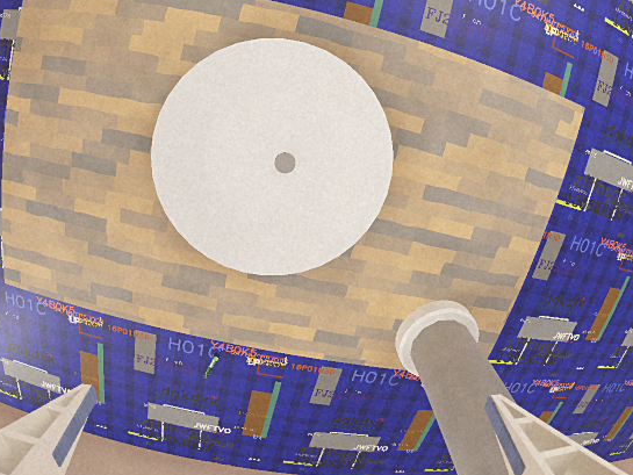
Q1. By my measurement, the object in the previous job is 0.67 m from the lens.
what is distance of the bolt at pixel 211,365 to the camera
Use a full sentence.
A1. The bolt at pixel 211,365 sits 0.438 m from the camera.

